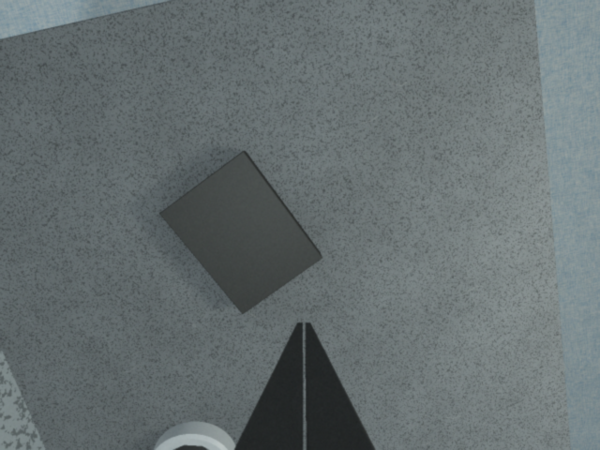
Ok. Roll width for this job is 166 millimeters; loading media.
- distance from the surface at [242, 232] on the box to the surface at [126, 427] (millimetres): 249
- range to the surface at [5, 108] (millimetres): 303
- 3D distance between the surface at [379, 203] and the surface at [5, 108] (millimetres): 340
